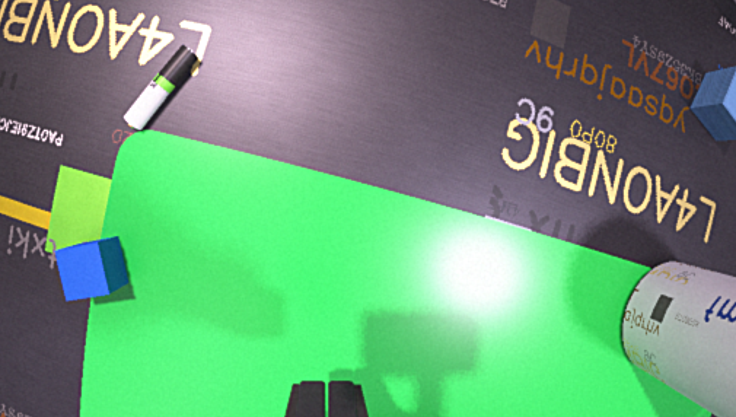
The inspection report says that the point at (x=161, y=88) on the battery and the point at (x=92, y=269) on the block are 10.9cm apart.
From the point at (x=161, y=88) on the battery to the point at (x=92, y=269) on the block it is 10.9cm.
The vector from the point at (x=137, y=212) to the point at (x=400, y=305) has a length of 16.7cm.
